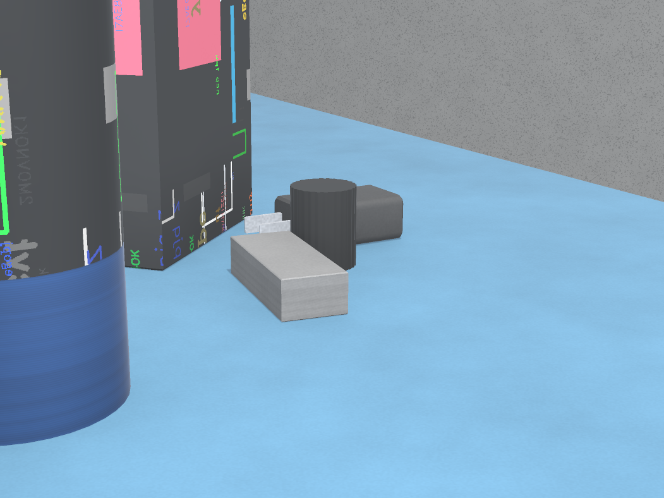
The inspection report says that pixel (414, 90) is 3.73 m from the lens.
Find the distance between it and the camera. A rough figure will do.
3.73 m

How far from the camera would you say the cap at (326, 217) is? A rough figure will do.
approx. 0.49 m

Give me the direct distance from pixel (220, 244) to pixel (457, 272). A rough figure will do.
approx. 0.12 m

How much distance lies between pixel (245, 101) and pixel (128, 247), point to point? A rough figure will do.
approx. 0.12 m

